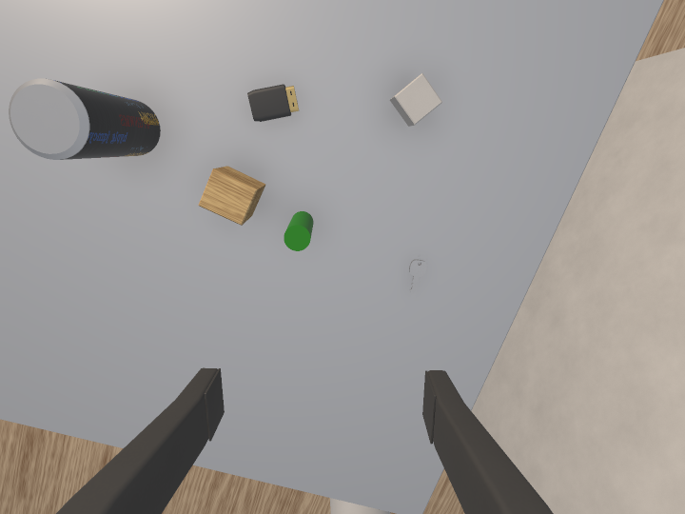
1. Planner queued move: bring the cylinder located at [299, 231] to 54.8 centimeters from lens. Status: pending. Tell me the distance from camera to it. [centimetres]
35.9
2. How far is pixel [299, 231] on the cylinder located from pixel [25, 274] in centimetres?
31.7
